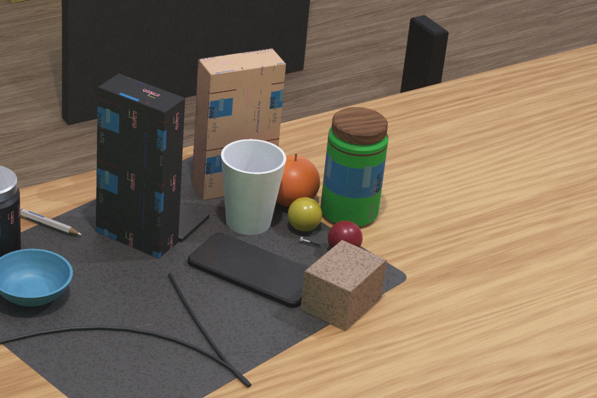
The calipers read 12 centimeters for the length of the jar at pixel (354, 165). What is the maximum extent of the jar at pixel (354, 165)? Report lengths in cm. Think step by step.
Physical size ≈ 12.0 cm, as given
So the length is 12.0 cm.
